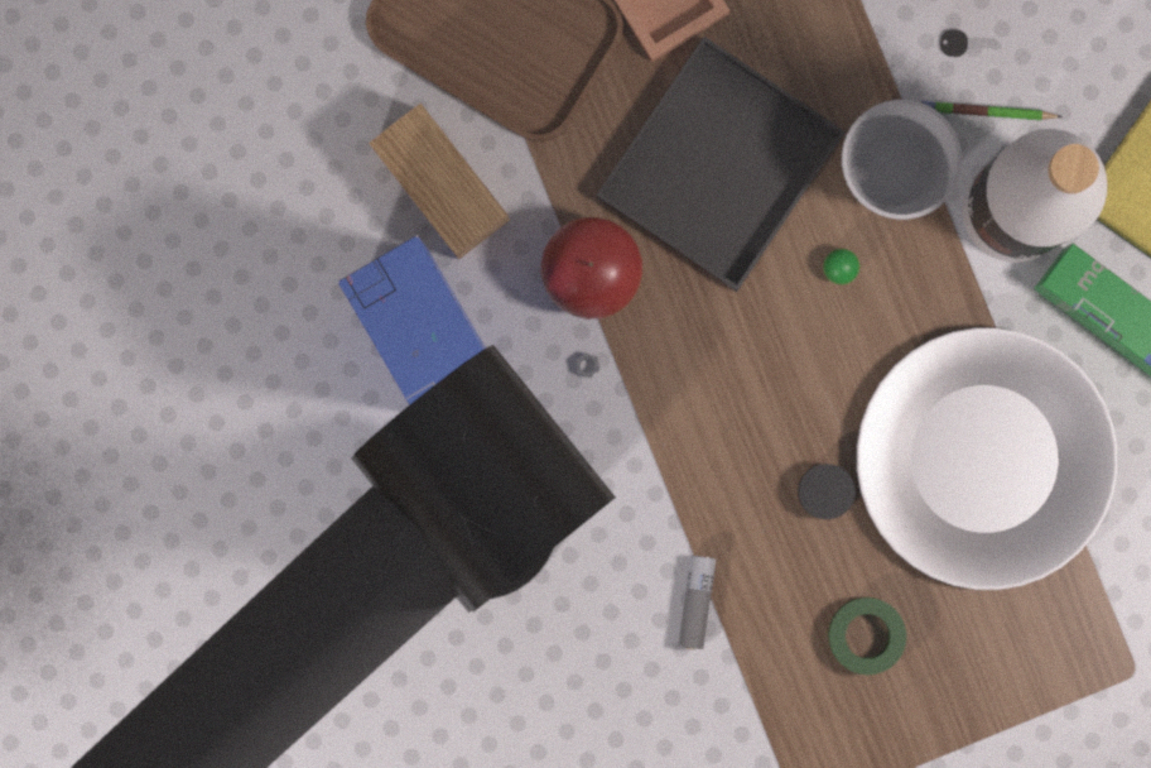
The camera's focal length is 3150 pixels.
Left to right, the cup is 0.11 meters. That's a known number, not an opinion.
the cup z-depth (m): 2.99
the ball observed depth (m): 2.96
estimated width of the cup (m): 0.11
